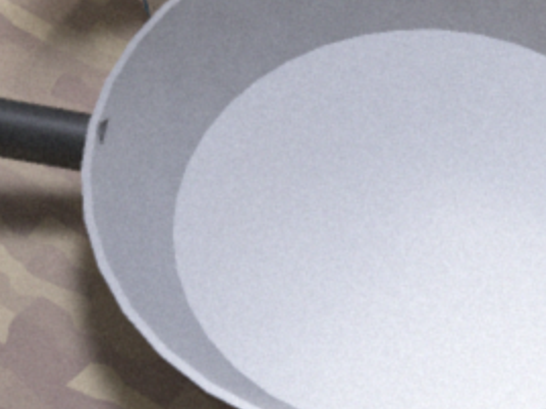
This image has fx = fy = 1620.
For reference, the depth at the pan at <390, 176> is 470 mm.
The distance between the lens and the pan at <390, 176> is 470 mm.
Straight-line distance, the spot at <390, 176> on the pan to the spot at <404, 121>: 21 mm.
